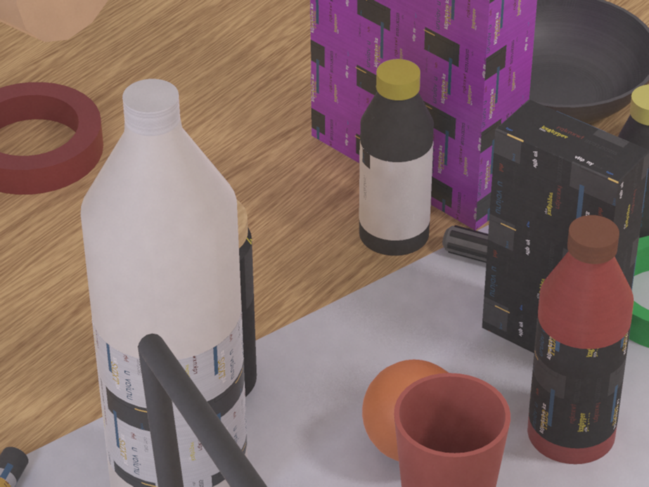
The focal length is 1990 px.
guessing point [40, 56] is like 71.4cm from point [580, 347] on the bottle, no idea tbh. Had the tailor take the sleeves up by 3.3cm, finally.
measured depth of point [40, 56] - 162.6cm
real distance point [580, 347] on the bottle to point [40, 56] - 60.5cm
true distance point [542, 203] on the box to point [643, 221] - 16.7cm
